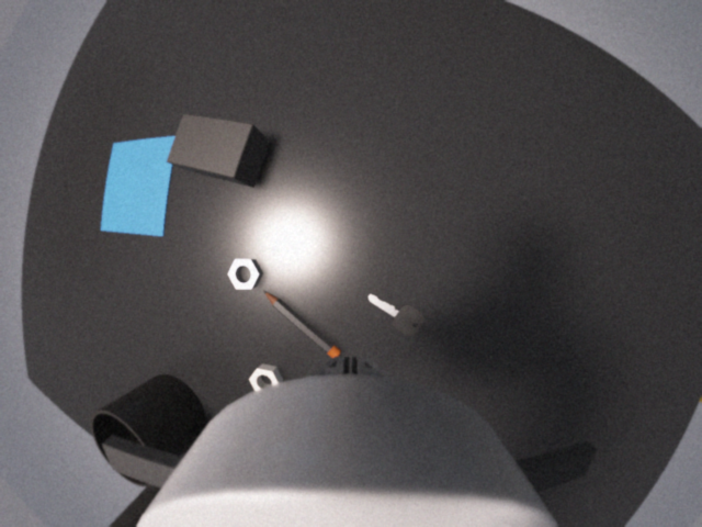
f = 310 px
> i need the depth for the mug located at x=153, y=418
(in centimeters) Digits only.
21.3
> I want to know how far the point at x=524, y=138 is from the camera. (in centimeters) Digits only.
24.7
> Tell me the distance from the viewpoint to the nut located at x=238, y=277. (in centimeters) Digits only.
26.6
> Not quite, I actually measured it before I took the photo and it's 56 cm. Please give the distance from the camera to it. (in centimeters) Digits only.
56
